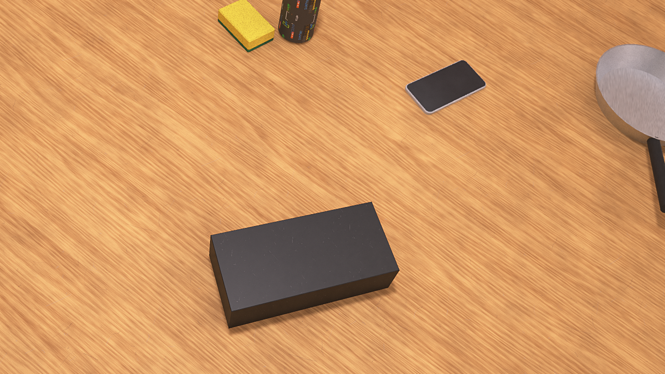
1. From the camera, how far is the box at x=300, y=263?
91.7 cm
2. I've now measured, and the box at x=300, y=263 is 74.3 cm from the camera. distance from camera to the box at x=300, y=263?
74.3 cm
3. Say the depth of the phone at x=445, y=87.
98.8 cm
